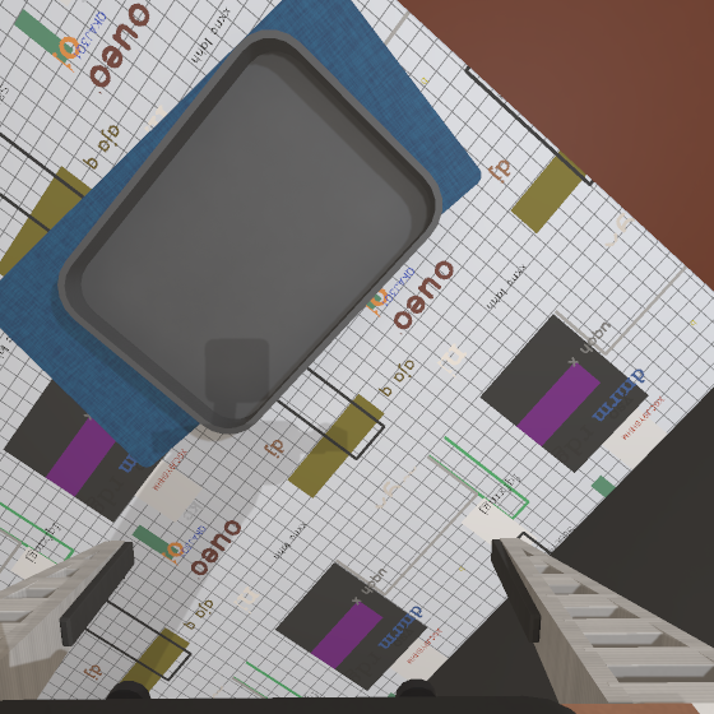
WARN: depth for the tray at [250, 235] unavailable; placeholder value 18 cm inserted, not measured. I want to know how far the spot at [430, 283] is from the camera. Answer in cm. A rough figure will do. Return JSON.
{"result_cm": 42}
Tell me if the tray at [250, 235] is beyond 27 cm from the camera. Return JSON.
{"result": true}
